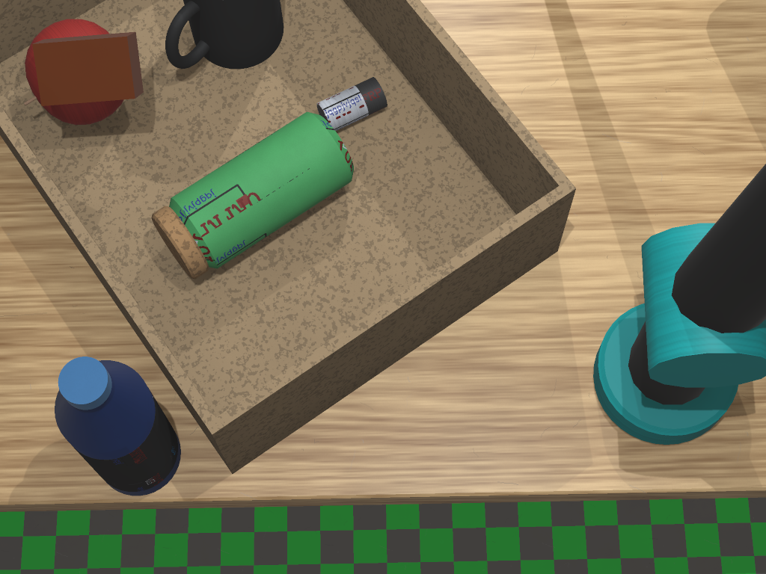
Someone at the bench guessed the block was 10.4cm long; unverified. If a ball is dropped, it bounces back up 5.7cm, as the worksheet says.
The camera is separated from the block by 102cm.
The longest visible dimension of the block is 7.3cm.
